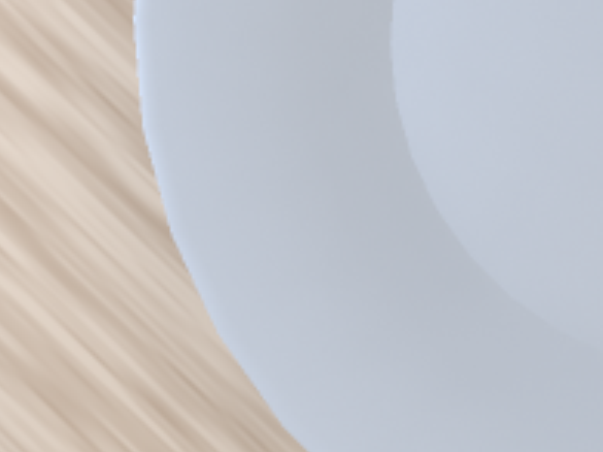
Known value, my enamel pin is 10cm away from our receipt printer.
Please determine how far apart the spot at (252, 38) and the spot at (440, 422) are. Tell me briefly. Just about 7cm.
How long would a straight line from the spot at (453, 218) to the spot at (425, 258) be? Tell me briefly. Roughly 1cm.
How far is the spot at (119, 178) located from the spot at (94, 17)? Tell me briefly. roughly 3cm
